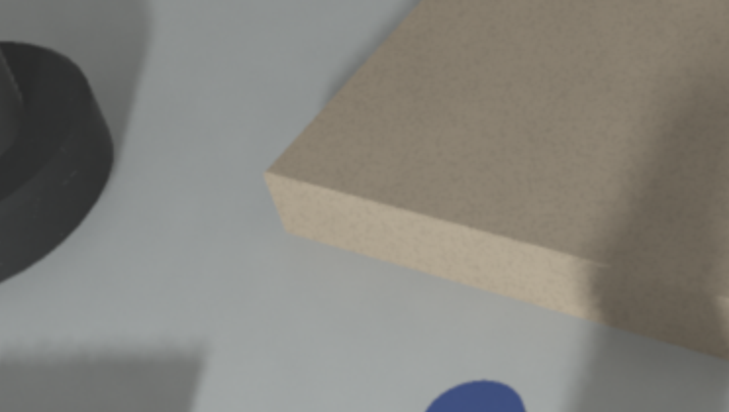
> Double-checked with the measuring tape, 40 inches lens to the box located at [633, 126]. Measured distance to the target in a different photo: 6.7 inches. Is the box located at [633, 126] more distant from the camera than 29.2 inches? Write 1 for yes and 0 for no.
1
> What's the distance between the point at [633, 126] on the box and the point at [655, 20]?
around 2.6 inches
